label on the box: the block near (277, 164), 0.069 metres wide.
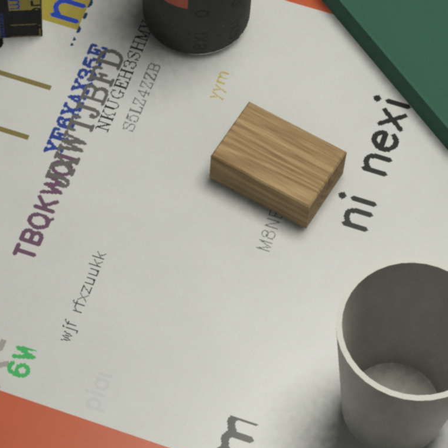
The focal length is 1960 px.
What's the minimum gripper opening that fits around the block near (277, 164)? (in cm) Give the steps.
Real span = 6.9 cm (your figure)
So the width is 6.9 cm.
